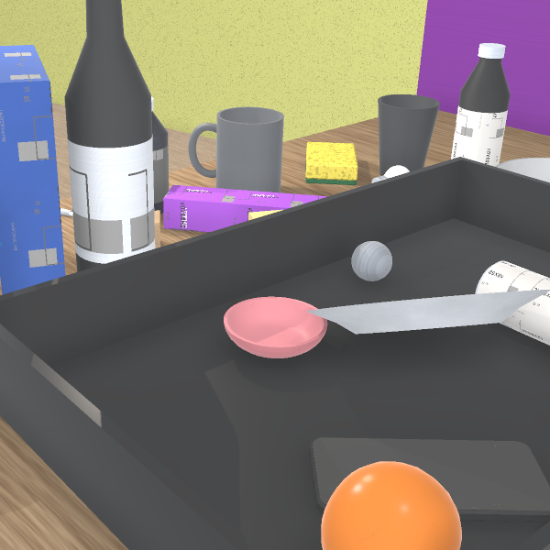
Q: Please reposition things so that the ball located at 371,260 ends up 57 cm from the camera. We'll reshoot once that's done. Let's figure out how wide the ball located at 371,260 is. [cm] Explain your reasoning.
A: Depth ≈ 79.1 cm
Edge pixels: (357, 275), (386, 246)
Apparent span = √((386 − 357)² + (275 − 246)²) = 41 px
Focal length ≈ 820 px
Physical span = depth × apparent span / focal length = 79.1 × 41 / 820 = 4.0 cm
